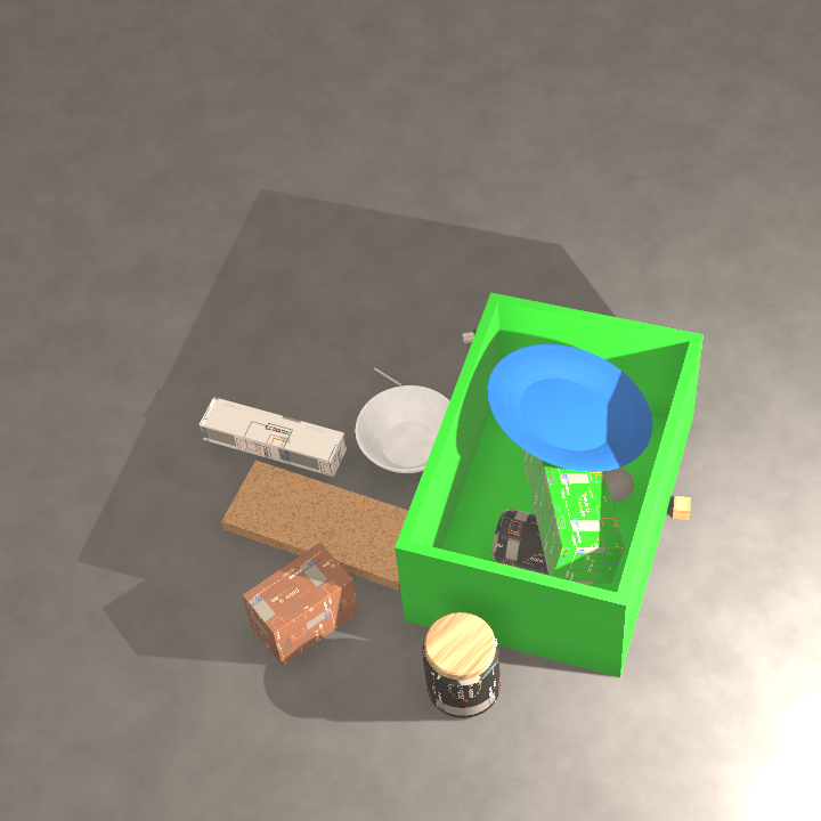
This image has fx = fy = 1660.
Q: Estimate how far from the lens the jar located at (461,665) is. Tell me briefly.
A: It's 1.83 metres away.
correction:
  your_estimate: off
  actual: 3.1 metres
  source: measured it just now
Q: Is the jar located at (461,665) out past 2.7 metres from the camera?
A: yes
